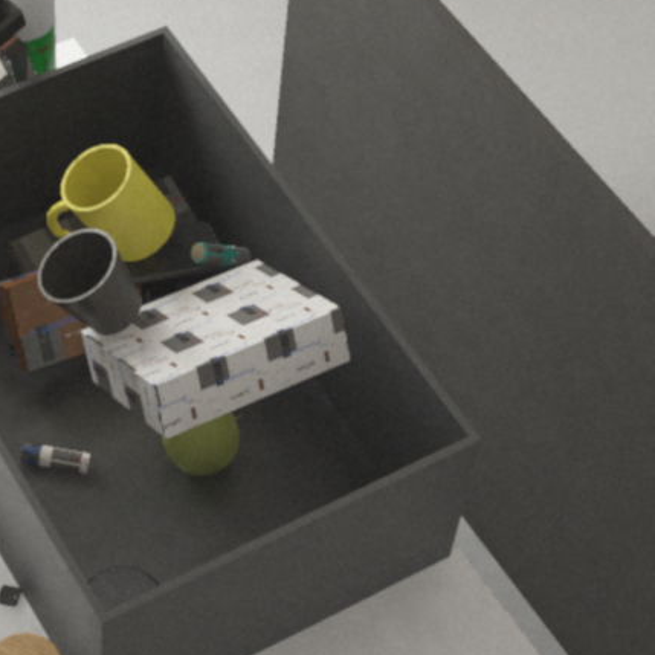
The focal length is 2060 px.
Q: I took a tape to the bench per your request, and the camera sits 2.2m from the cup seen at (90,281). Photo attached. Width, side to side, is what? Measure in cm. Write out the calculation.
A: Distance from the camera = 220.0 cm (from the question)
Edge pixels: (55, 302), (126, 267)
Size in pixels = sqrt((126 - 55)^2 + (302 - 267)^2) = 79 px
Actual size = distance from the camera * size in pixels / focal length = 220.0 * 79 / 2060 = 8.4 cm
